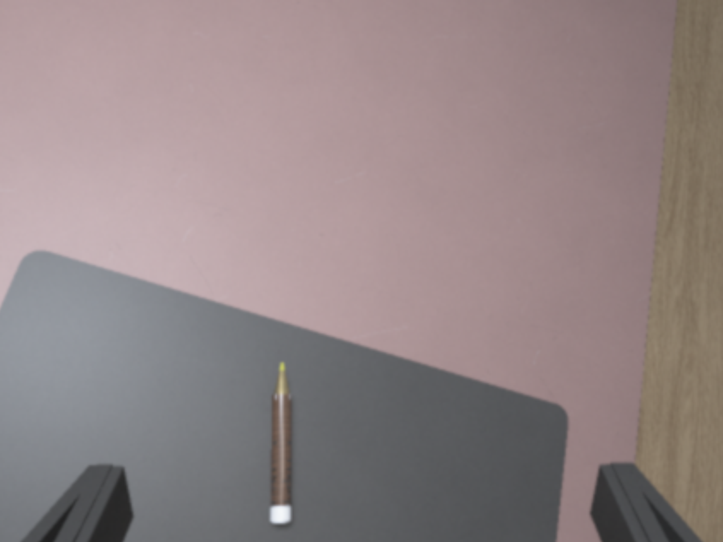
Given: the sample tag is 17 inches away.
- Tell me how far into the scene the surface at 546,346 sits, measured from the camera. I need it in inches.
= 17.7
